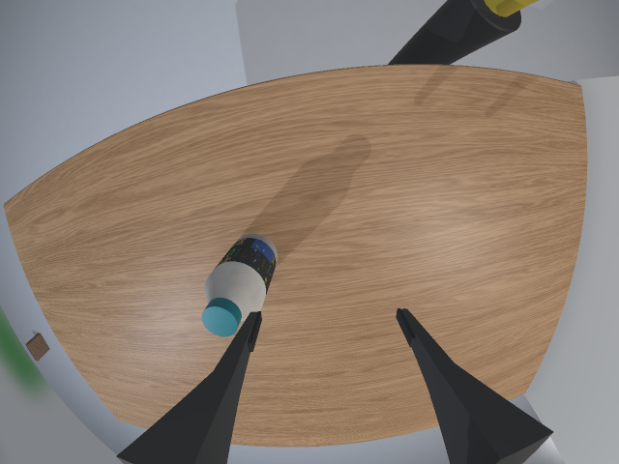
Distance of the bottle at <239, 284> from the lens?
The camera depth at the bottle at <239, 284> is 20.9 cm.
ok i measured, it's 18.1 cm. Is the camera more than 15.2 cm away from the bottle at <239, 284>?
yes
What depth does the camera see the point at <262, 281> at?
The point at <262, 281> has a depth from the camera of 20.1 cm.
